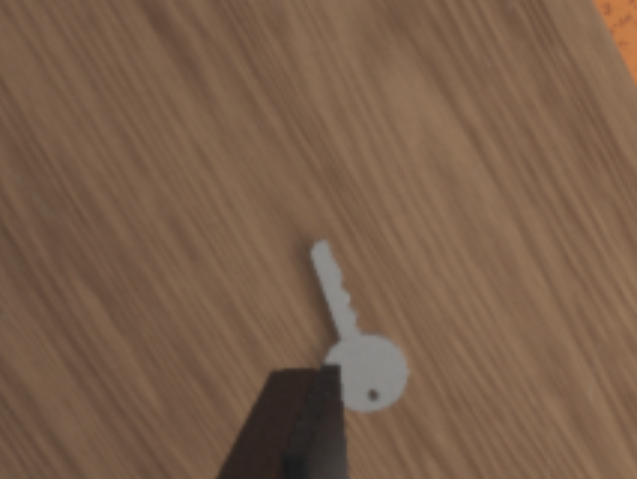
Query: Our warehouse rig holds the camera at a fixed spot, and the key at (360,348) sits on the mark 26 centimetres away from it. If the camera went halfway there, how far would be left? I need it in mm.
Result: 130 millimeters.
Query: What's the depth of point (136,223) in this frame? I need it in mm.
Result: 264 millimeters.
